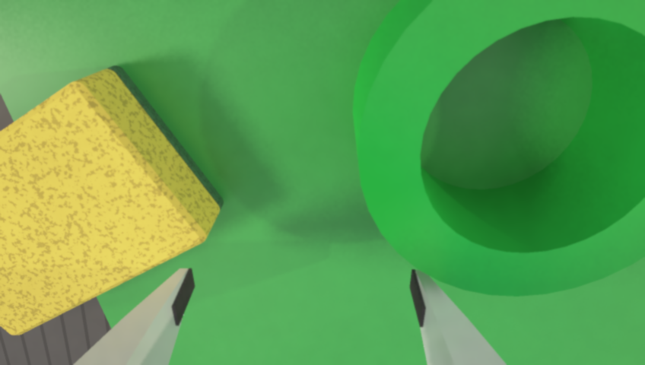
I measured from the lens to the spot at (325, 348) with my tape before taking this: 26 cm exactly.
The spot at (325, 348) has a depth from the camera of 26 cm.
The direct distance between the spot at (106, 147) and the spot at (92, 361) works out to 7.9 cm.
